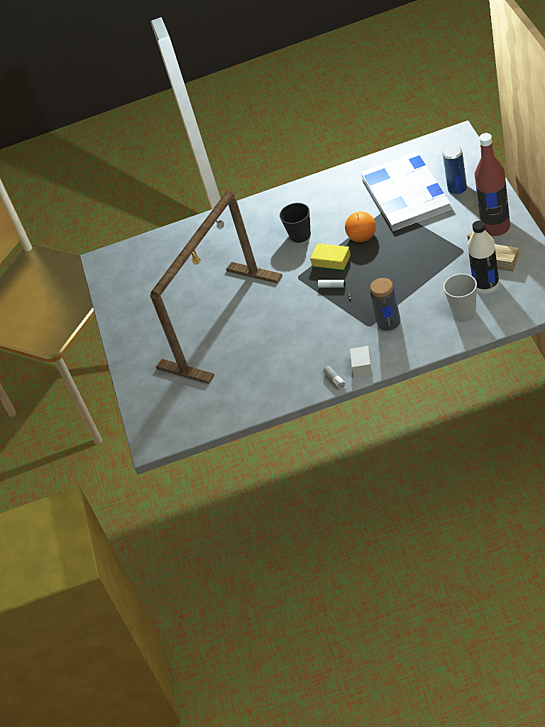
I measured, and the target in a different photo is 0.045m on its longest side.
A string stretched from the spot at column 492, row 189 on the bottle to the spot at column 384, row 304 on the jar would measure 0.4m.
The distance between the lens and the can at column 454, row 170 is 3.5m.
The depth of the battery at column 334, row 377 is 3.2m.
